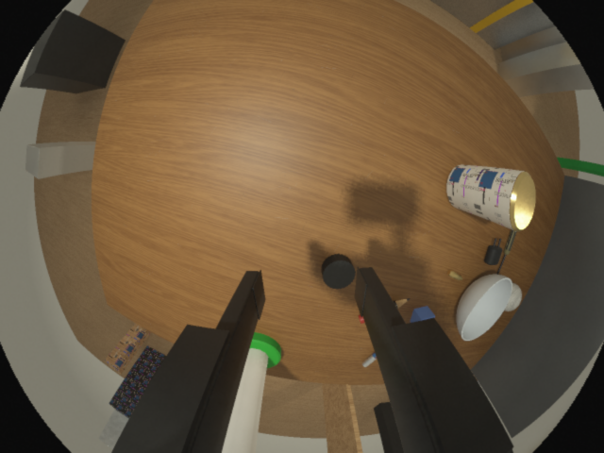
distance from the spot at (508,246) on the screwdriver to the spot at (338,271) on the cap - 0.371 m
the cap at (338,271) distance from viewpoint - 0.244 m
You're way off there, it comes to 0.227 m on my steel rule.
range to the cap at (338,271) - 0.227 m
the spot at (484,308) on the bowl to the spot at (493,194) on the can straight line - 0.291 m
